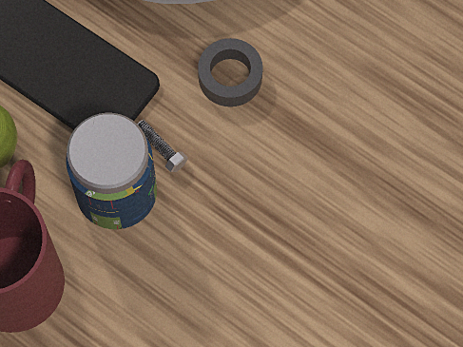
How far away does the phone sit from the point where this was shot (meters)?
1.08m.
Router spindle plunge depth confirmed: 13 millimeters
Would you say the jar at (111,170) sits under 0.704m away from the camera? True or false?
False.
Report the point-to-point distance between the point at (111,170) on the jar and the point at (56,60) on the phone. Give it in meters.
0.161m.
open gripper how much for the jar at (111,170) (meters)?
0.06m.
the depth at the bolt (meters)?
1.048m.
